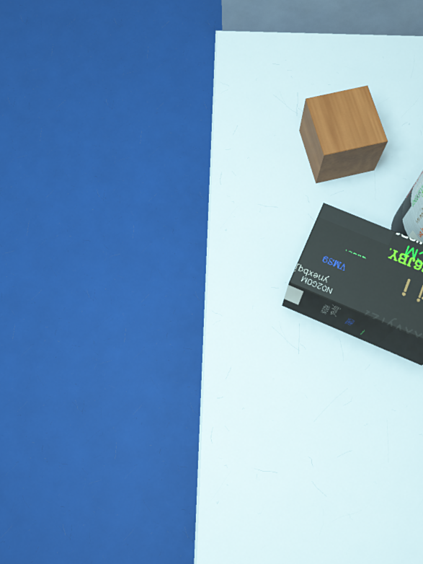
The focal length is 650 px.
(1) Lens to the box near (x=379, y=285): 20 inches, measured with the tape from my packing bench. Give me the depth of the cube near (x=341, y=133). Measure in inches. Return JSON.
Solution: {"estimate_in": 22.2}
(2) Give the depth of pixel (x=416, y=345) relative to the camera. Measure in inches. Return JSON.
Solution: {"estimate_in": 20.3}
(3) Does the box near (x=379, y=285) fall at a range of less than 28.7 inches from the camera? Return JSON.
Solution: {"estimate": true}
